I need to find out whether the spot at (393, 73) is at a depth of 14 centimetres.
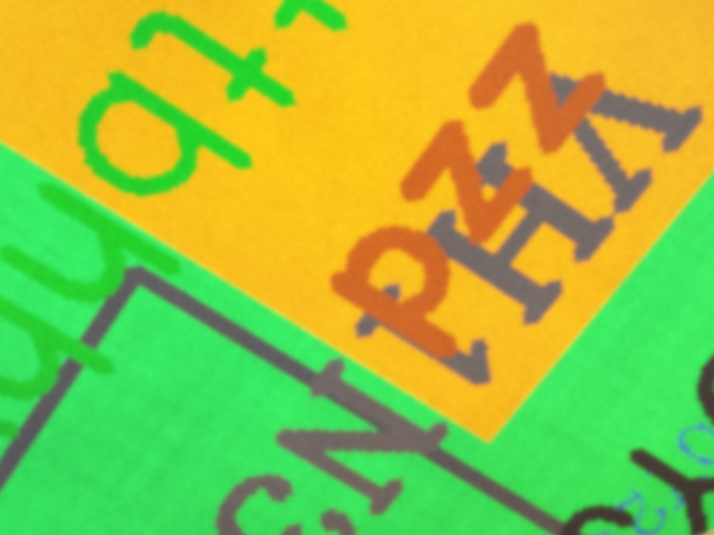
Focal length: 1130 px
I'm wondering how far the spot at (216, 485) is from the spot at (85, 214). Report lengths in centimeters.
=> 3.8cm
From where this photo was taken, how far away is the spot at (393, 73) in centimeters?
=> 12.3cm
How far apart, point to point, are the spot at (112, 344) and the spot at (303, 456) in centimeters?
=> 2.7cm
